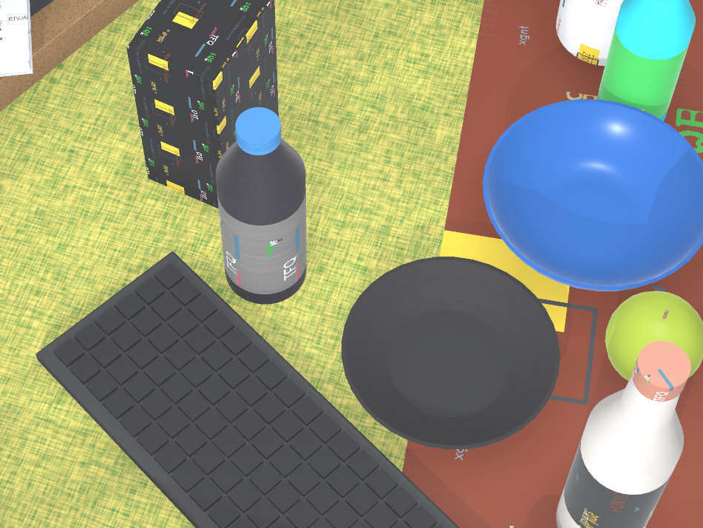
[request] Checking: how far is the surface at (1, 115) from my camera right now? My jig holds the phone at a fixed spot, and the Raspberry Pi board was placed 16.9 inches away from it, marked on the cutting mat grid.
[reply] 48.6 inches
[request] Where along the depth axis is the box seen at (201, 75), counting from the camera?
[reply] 41.4 inches
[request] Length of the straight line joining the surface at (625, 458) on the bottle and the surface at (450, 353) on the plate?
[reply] 9 inches
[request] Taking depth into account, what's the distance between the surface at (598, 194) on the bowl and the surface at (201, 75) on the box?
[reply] 13.4 inches
